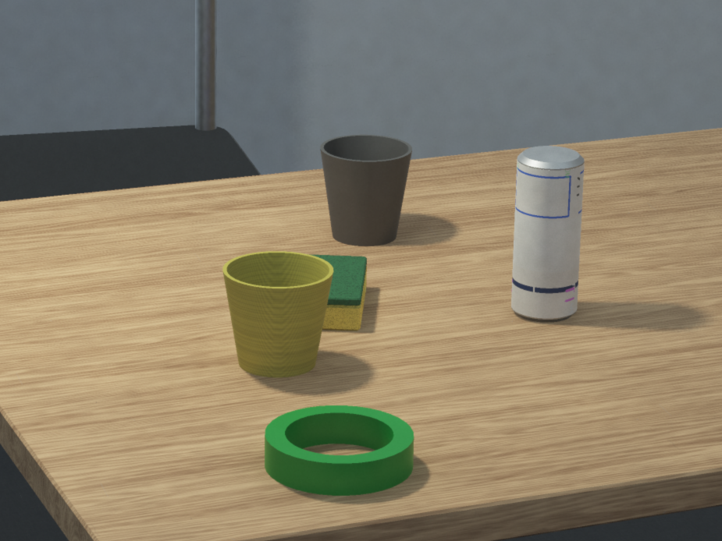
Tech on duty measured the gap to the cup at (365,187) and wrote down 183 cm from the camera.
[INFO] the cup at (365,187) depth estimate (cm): 183
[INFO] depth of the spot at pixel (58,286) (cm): 177
